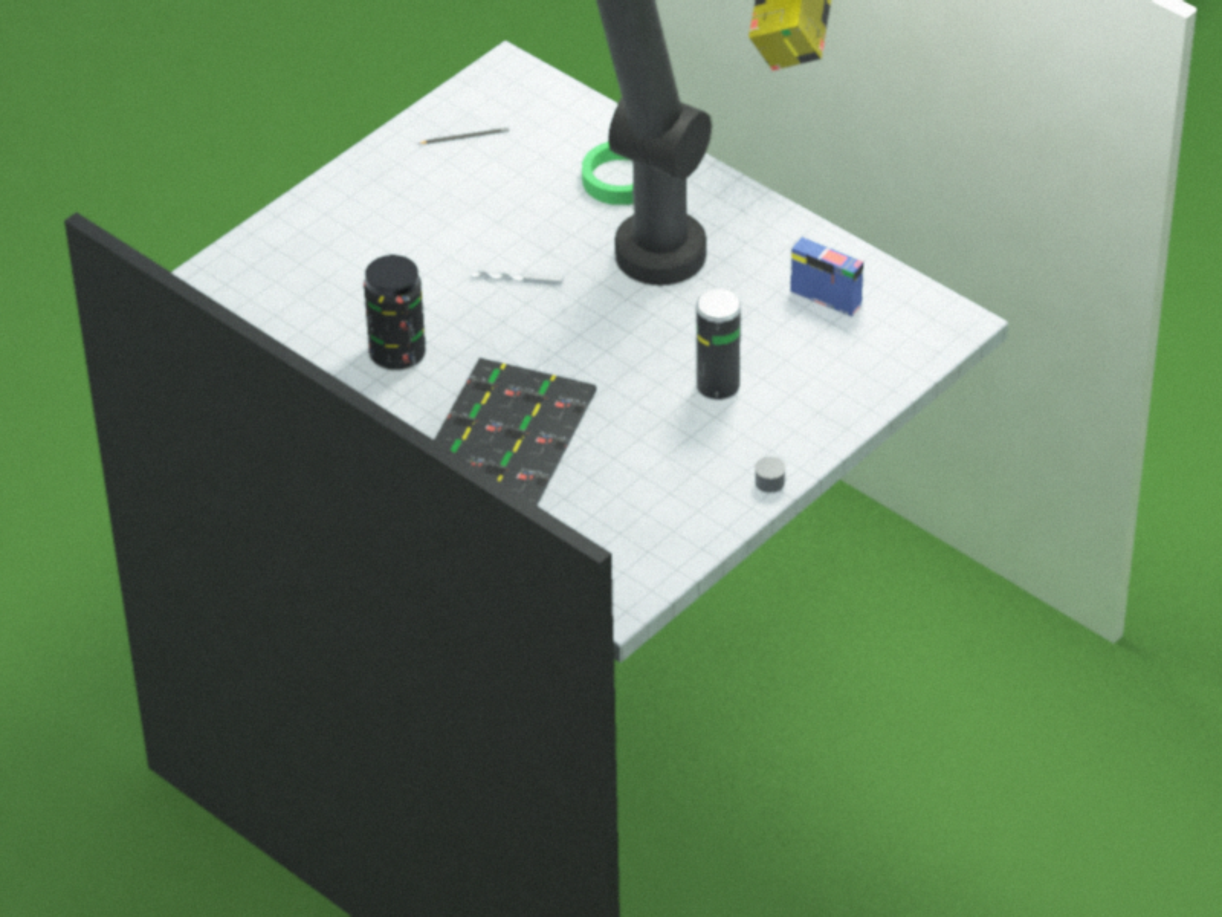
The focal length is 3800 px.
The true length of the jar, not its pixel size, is 0.14 m.
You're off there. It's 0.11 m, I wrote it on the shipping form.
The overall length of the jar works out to 0.11 m.
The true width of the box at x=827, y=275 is 0.07 m.
